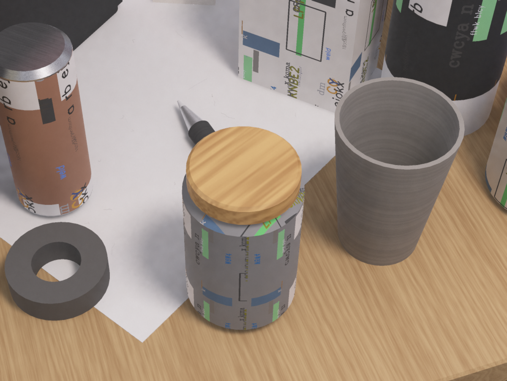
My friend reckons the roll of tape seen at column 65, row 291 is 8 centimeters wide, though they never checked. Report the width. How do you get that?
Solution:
Depth ≈ 62.4 cm
Edge pixels: (8, 283), (107, 258)
Apparent size = √((107 − 8)² + (283 − 258)²) = 102 px
Focal length ≈ 980 px
Real size = depth × apparent size ÷ focal length = 62.4 × 102 ÷ 980 = 6.5 cm
